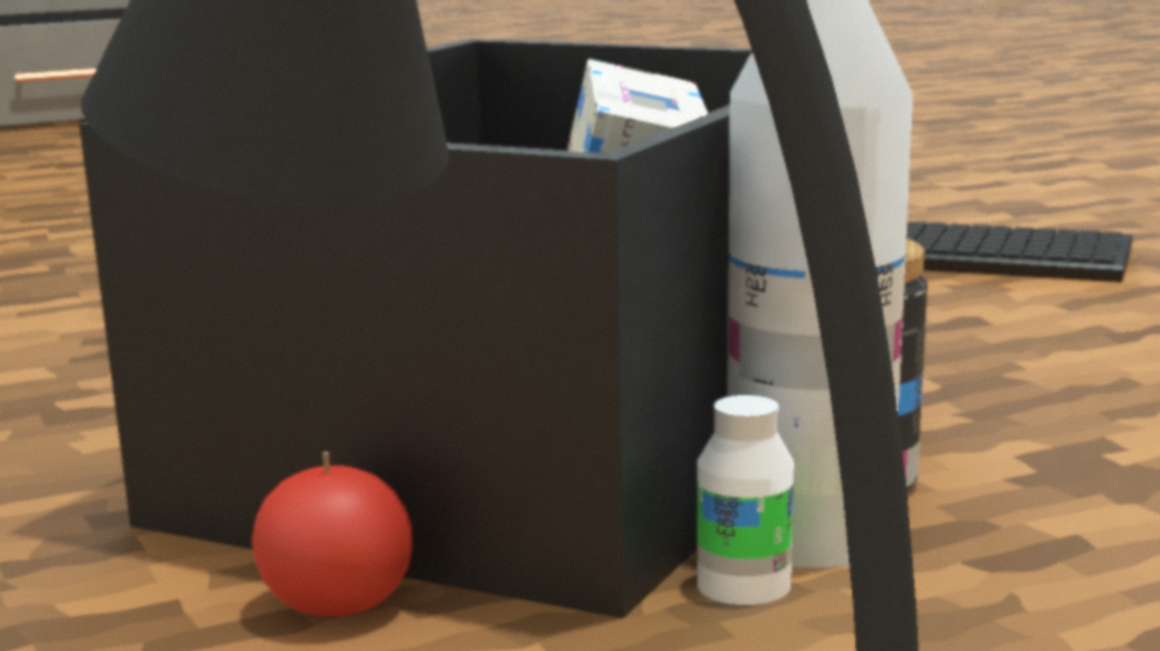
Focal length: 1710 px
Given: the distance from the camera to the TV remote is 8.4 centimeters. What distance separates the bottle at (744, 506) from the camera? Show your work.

Physical size ≈ 10.1 cm
Edge pixels: (745, 396), (745, 603)
Apparent size = 603 - 396 = 207 px
Distance = focal length * physical size / apparent size = 1710 * 10.1 / 207 = 83.4 cm
